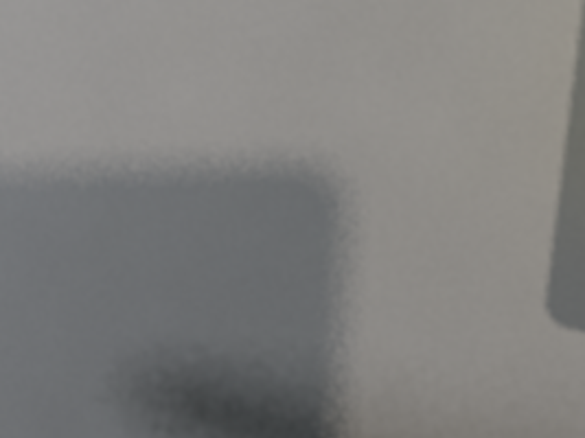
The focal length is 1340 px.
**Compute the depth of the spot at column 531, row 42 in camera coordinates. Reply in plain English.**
0.14 m or so.

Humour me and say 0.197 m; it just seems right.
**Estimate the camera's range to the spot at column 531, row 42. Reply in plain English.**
About 0.14 m from the camera.

